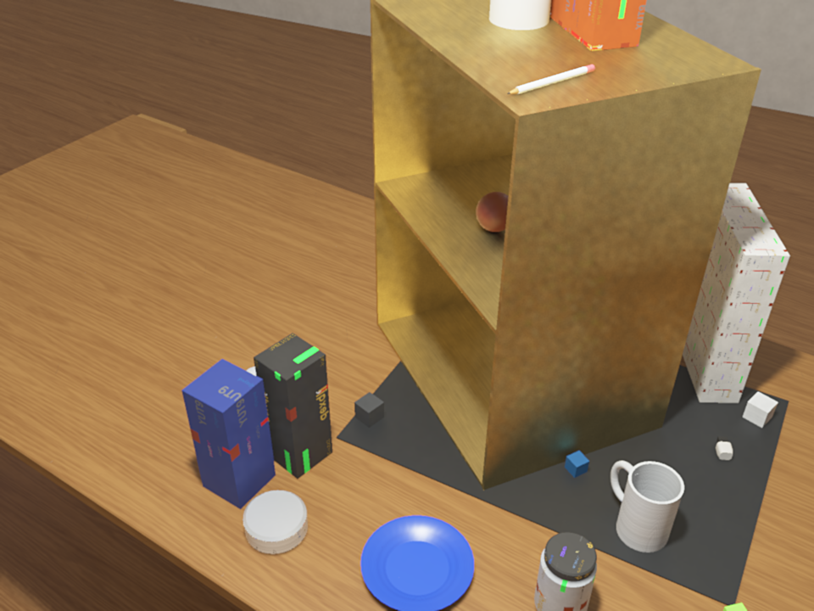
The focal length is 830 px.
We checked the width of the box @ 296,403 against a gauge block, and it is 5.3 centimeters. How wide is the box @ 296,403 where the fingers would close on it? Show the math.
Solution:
Real span ≈ 5.3 cm, as given
No estimate is needed, so the answer is 5.3 cm.
